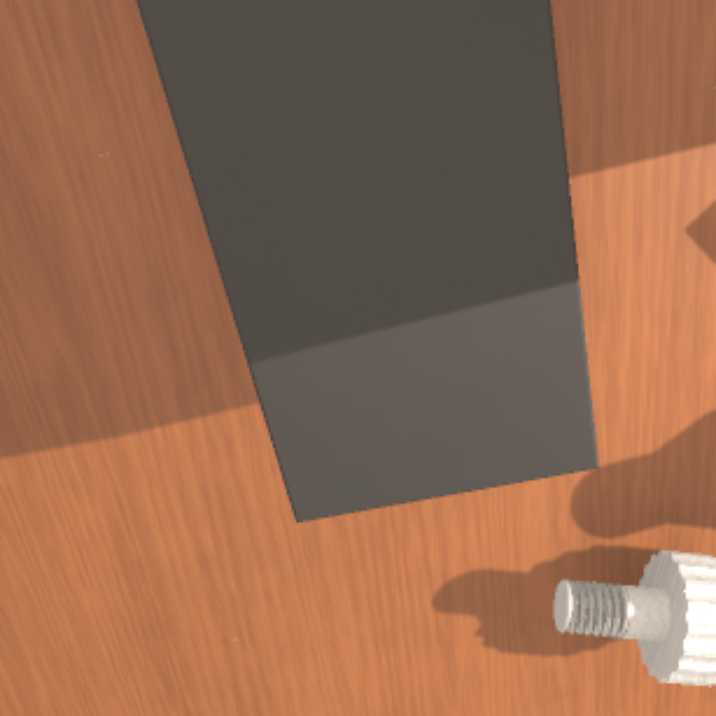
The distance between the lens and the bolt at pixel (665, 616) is 25.3 centimetres.
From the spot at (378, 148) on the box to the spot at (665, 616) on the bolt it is 20.3 centimetres.
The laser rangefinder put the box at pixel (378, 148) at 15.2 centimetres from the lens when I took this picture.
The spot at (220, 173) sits 15.6 centimetres from the camera.
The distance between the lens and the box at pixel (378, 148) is 15.2 centimetres.
